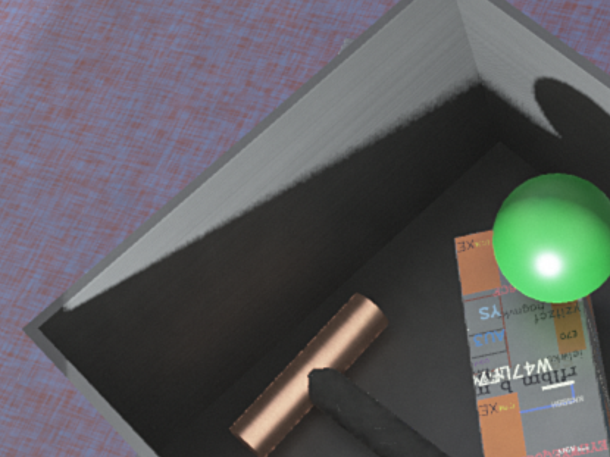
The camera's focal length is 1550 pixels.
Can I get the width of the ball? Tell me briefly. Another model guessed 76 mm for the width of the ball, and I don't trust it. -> Around 64 mm across.
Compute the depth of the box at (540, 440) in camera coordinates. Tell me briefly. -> Close to 786 mm.
